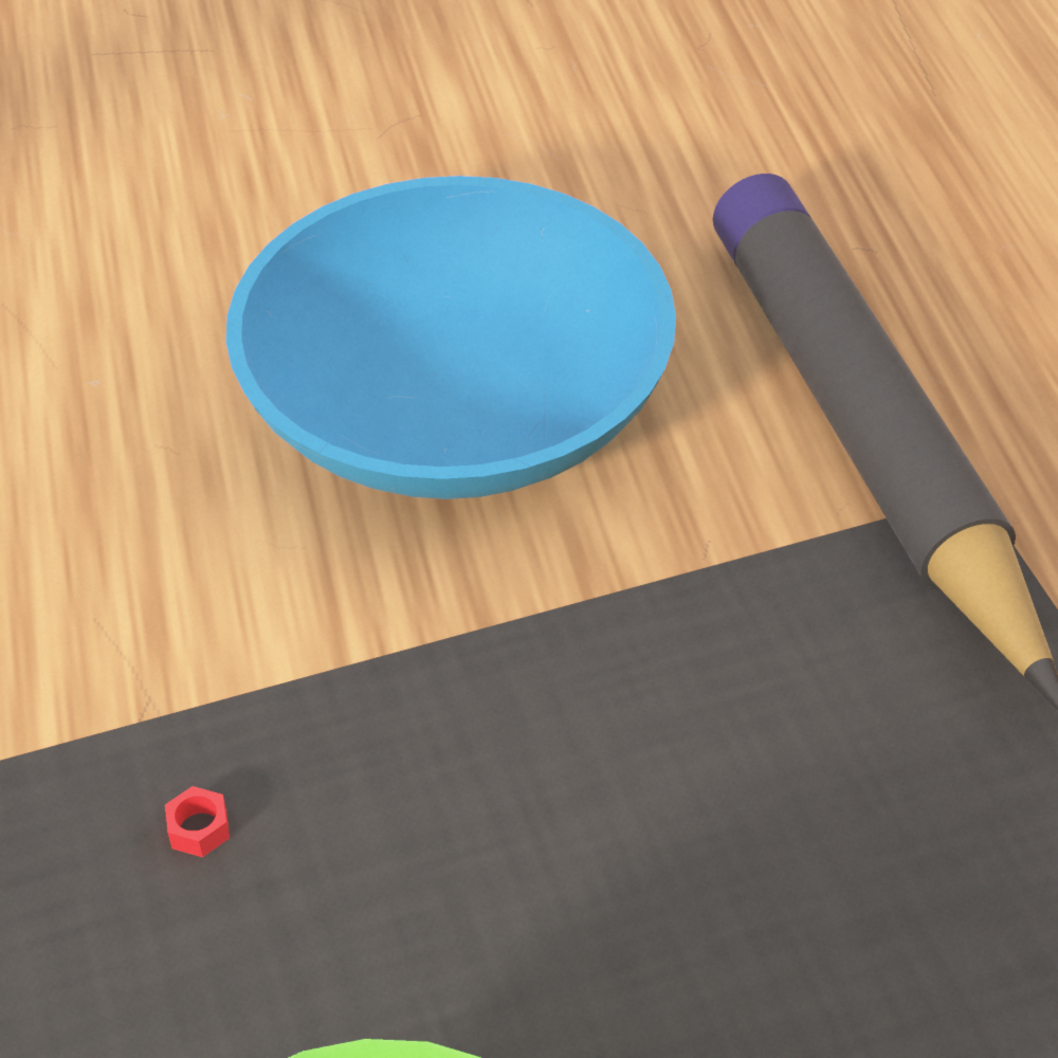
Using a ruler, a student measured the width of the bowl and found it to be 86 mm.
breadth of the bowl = 86 mm
